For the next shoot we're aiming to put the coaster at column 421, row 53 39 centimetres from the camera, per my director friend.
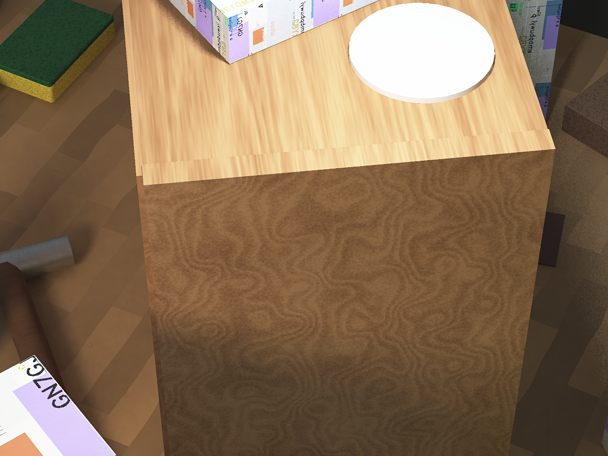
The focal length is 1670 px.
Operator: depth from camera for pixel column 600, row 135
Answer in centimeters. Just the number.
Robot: 145.3
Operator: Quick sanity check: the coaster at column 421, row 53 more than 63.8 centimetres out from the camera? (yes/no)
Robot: yes
